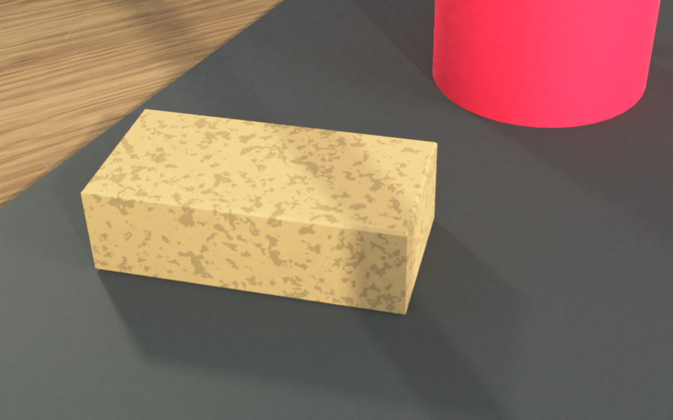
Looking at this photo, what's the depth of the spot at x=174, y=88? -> Maybe 40 centimetres.
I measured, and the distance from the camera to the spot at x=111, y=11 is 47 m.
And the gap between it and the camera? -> I think there's been a mix-up: it looks like 46.7 centimetres, not 47 m.
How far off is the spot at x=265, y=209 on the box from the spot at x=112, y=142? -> Straight line: 10.4 centimetres.
